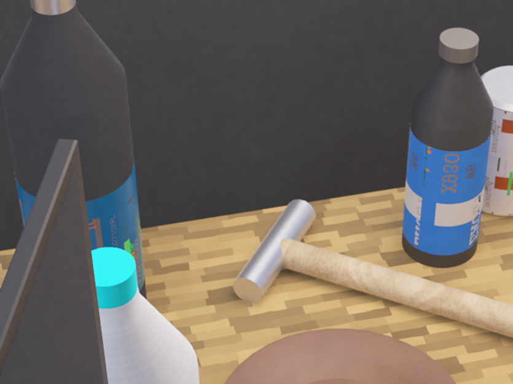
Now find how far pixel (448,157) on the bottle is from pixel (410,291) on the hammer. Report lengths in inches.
4.5 in

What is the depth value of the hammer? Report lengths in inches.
44 in

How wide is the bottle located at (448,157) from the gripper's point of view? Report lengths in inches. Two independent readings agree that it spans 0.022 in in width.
I think there's been a mix-up: it looks like 2.5 in, not 0.022 in.

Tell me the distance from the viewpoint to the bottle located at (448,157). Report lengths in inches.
43 in

